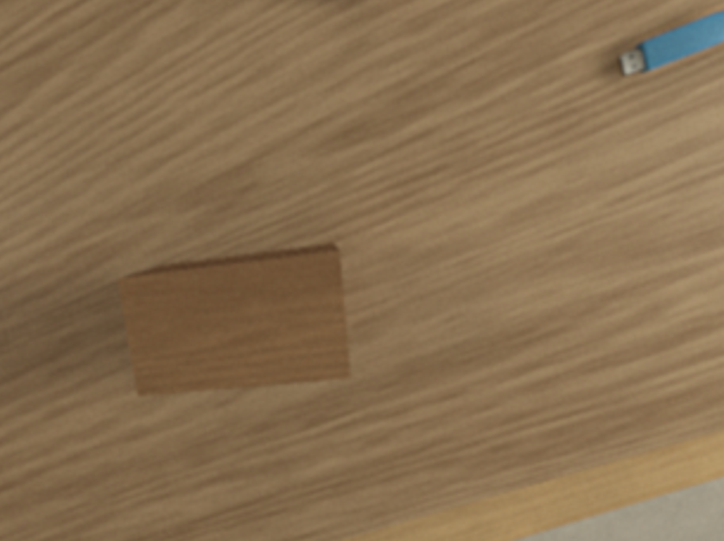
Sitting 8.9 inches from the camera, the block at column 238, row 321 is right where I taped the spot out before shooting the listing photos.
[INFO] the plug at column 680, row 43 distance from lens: 11.6 inches
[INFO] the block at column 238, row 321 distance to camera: 8.9 inches
